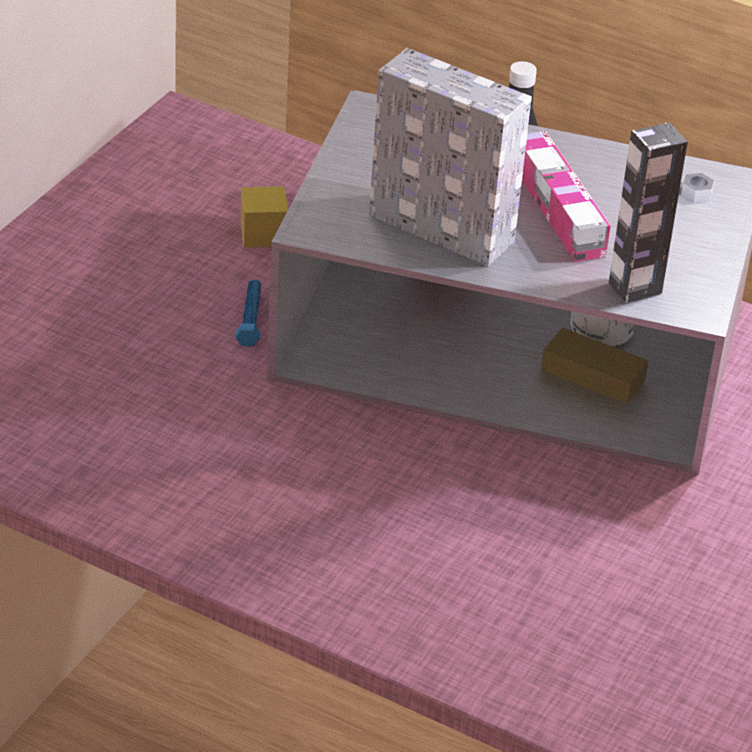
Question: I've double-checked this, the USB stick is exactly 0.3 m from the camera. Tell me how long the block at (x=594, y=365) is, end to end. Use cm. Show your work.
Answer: Distance from the camera ≈ 265.6 cm
Opposite edges: (545, 346), (641, 383)
Span in the image = sqrt((641 - 545)^2 + (383 - 346)^2) = 103 px
Focal length ≈ 2370 px
Physical span = distance from the camera * span in the image / focal length = 265.6 * 103 / 2370 = 11.5 cm
